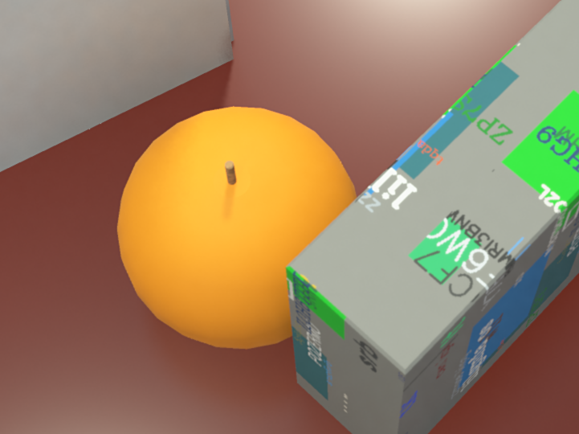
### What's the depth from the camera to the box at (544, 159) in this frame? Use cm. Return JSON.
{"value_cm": 35.3}

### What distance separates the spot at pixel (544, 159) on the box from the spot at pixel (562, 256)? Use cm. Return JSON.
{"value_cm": 5.2}

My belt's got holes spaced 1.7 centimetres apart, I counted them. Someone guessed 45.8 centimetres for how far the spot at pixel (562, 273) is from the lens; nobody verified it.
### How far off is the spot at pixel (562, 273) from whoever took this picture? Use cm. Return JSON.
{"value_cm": 41.9}

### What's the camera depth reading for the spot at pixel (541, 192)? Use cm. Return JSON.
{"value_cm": 35}

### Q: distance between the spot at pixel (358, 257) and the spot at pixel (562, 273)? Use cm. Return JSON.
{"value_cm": 9.8}

